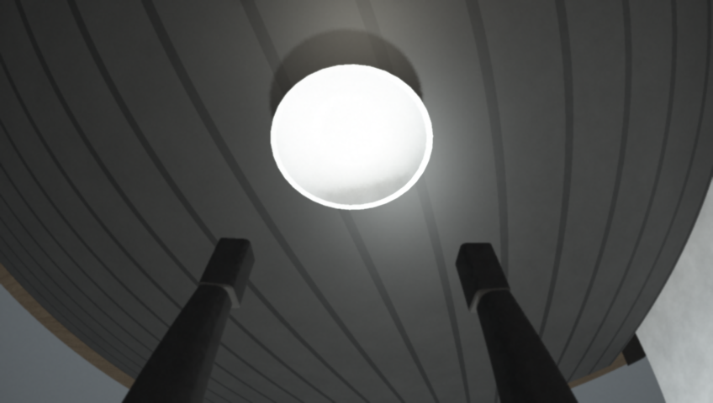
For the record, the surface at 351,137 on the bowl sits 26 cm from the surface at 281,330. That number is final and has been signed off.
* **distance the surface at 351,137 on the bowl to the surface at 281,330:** 26 cm
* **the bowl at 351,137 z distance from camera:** 20 cm
